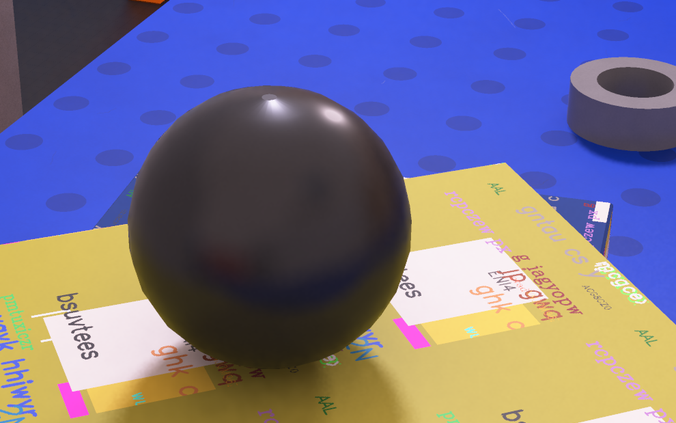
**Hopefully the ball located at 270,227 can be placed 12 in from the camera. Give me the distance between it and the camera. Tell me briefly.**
Depth: 11.2 in.

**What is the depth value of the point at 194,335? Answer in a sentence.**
I'd say 11.8 in.

